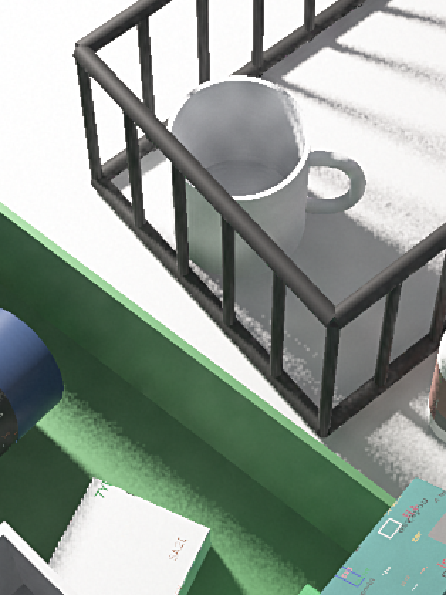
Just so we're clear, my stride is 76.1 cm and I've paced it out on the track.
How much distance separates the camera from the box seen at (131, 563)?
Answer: about 113.1 cm
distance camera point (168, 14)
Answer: about 133.6 cm
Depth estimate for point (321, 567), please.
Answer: about 115.8 cm
